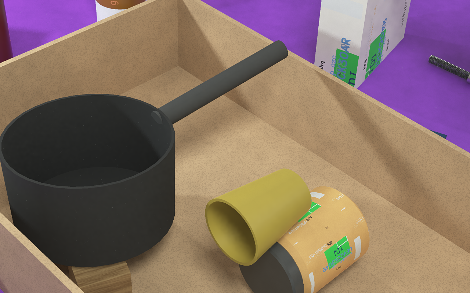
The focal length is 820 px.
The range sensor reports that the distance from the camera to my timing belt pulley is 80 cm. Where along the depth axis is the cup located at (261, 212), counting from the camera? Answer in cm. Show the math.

True size ≈ 6.0 cm
Endpoints: (236, 188), (282, 235)
Apparent size = √((282 - 236)² + (235 - 188)²) = 66 px
Depth = focal length × true size / apparent size = 820 × 6.0 / 66 = 74.5 cm
